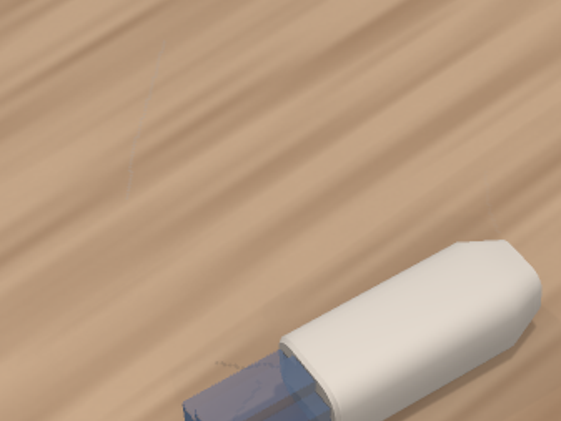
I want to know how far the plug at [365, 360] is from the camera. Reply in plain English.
The camera sees the plug at [365, 360] at a depth of 26 centimetres.

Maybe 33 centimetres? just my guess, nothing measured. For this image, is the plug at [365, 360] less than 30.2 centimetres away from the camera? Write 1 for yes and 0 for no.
1

